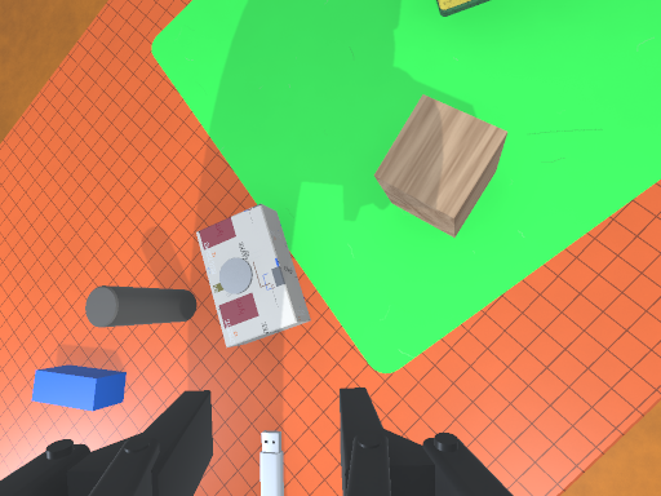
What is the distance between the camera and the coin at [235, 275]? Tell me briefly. It's roughly 26 cm from the lens.
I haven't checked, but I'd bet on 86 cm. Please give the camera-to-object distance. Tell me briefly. It's 26 cm away.
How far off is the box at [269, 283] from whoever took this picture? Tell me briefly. 26 cm, roughly.
